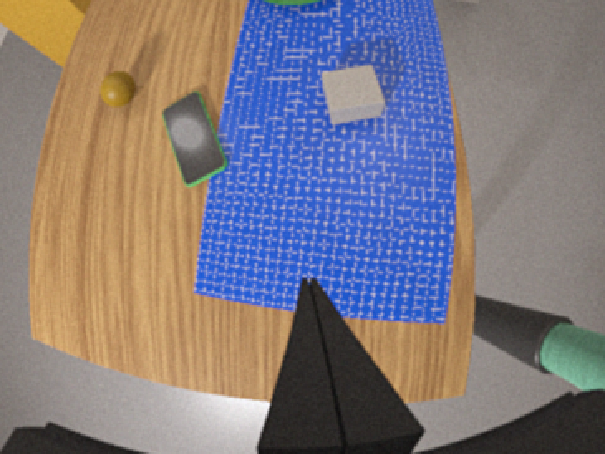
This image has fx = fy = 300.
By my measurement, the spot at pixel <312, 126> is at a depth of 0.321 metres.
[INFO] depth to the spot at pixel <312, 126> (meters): 0.321
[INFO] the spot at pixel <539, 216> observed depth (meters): 0.978
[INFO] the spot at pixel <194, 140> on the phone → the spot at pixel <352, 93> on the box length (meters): 0.19
